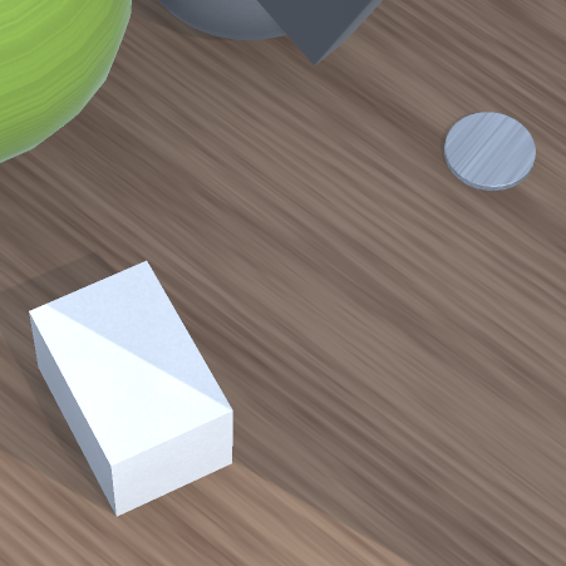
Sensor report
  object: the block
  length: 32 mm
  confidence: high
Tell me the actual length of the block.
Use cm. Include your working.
Actual size ~ 3.2 cm (from the question)
There's nothing to calculate: the length is 3.2 cm.
